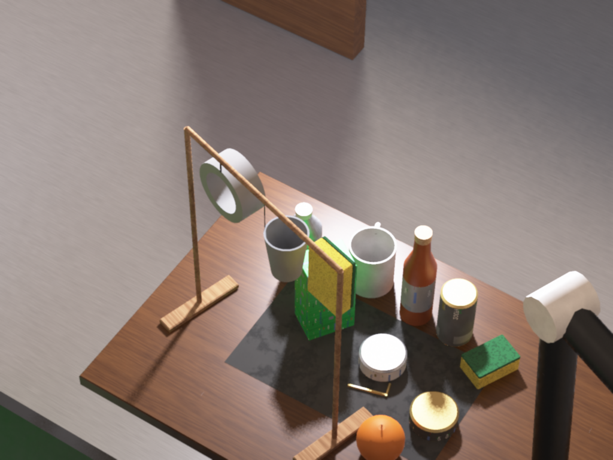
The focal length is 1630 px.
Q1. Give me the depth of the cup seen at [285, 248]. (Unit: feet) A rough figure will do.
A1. Approximately 9 ft.

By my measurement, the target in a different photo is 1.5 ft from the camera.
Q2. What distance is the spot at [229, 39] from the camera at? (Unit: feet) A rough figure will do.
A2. Approximately 15 ft.

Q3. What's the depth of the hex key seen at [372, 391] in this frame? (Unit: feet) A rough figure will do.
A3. Approximately 9 ft.

